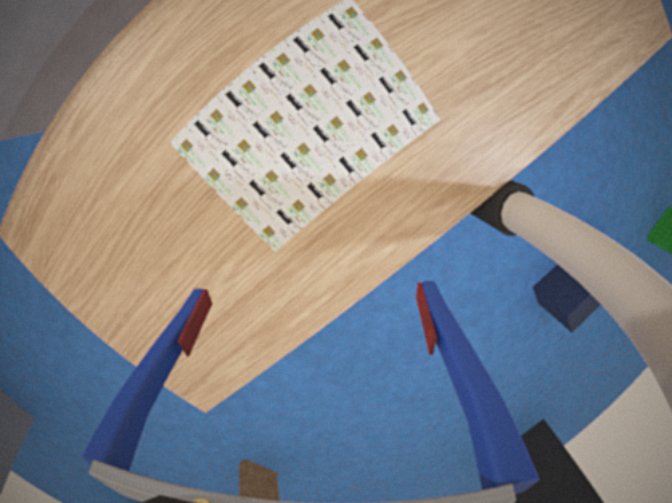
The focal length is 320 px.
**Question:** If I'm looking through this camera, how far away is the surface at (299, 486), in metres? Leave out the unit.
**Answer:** 1.945

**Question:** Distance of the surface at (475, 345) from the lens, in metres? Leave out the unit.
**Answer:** 1.599

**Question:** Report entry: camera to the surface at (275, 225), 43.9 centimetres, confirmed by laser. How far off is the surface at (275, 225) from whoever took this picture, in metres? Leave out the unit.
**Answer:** 0.439

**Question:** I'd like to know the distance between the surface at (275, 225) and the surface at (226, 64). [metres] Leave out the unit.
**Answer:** 0.227

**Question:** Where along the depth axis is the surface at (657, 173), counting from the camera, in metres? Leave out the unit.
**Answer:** 1.395

